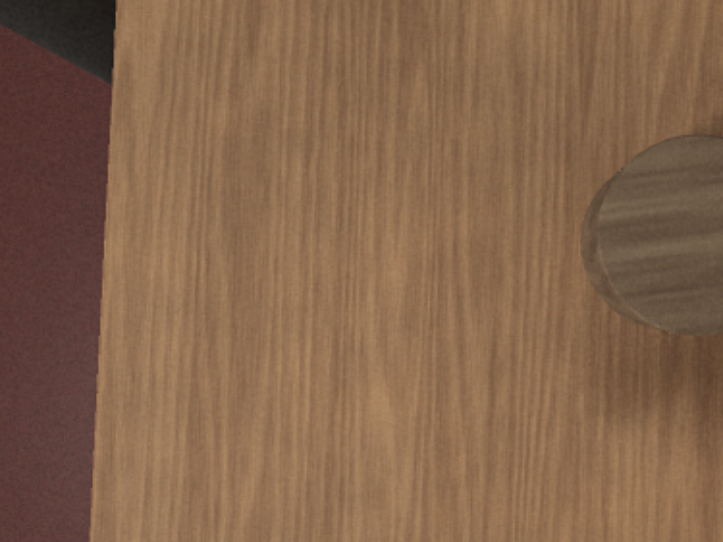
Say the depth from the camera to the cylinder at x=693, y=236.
23 centimetres
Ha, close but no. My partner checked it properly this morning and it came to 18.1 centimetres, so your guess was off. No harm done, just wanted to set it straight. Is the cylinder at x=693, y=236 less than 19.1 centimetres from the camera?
yes
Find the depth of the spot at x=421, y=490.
22.3 centimetres
